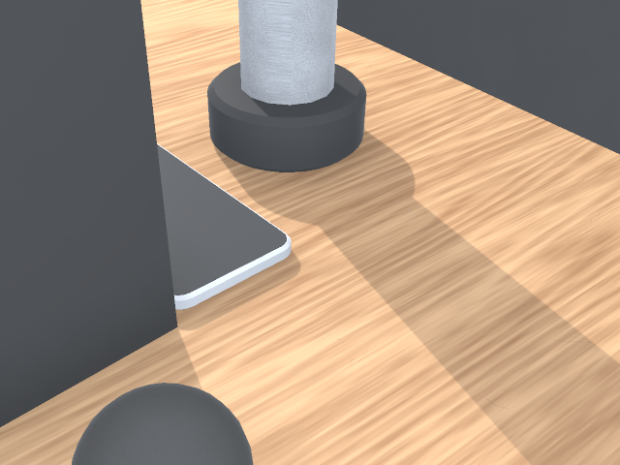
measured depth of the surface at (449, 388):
29.3 cm
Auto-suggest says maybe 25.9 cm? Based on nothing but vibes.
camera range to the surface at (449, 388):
29.3 cm
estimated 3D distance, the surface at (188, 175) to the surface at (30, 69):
18.6 cm
